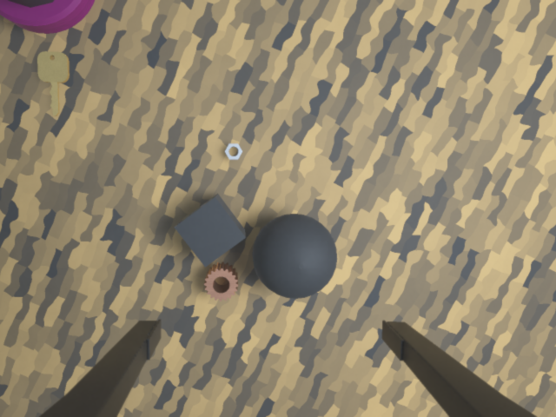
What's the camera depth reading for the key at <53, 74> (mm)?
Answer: 290 millimetres
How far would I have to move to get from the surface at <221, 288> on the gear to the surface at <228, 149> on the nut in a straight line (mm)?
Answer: 119 millimetres
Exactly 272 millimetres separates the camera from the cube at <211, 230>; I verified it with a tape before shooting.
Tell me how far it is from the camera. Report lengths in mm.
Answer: 272 millimetres
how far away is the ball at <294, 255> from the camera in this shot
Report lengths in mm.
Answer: 255 millimetres
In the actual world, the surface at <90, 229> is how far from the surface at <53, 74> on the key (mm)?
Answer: 127 millimetres
